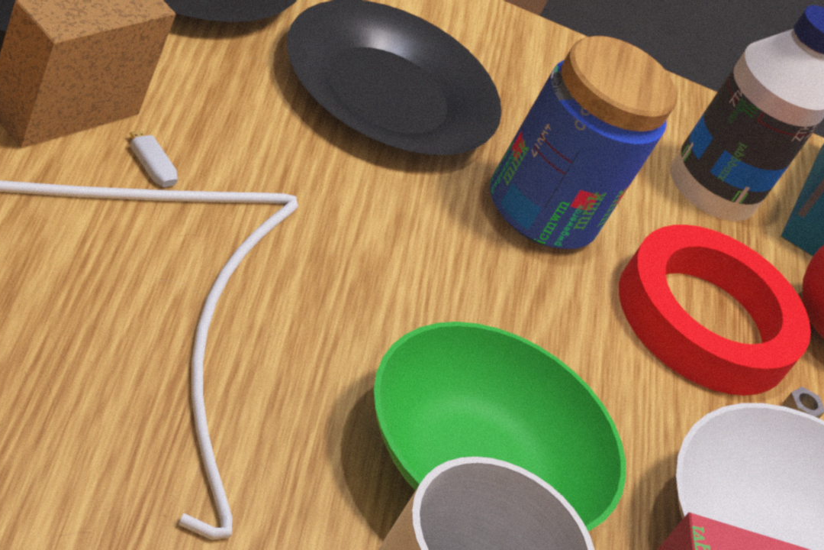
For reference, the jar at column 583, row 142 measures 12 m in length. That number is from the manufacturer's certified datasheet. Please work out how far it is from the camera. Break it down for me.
12 m can't be right, so I'll go by the picture.
Physical size ≈ 12.4 cm
Endpoints: (522, 234), (641, 50)
Apparent size = √((641 − 522)² + (234 − 50)²) = 219 px
Focal length ≈ 1710 px
Distance from the camera = focal length × physical size / apparent size = 1710 × 12.4 / 219 = 96.8 cm
